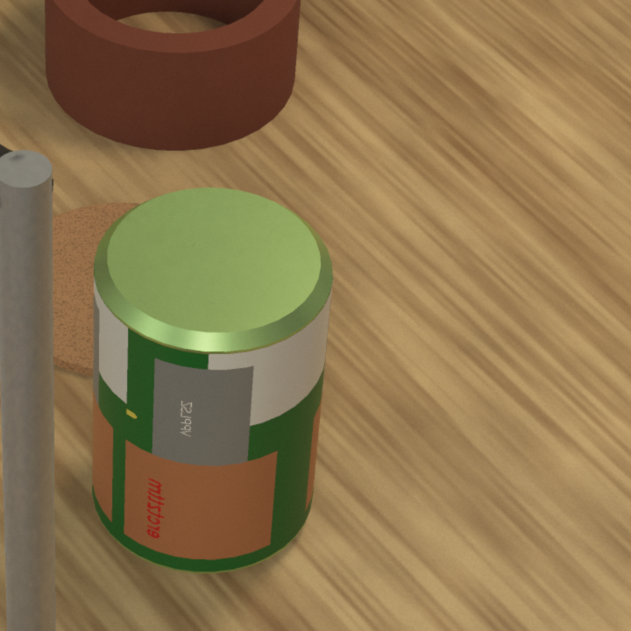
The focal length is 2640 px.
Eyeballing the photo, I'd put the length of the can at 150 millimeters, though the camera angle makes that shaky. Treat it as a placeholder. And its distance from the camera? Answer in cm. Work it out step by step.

Actual size: about 12.6 cm
Edge pixels: (209, 572), (214, 188)
Apparent size = sqrt((214 - 209)^2 + (572 - 188)^2) = 384 px
Depth = focal length * actual size / apparent size = 2640 * 12.6 / 384 = 86.6 cm
